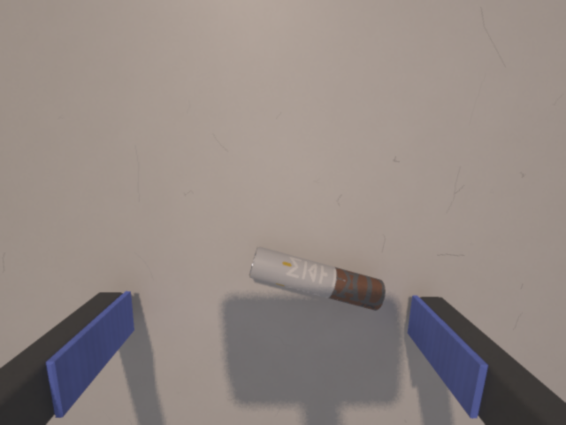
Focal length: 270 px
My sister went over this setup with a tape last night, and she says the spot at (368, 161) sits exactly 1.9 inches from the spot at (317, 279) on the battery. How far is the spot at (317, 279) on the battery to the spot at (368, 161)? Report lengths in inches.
1.9

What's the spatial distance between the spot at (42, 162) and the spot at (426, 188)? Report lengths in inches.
5.8

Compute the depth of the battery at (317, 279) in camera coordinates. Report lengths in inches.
4

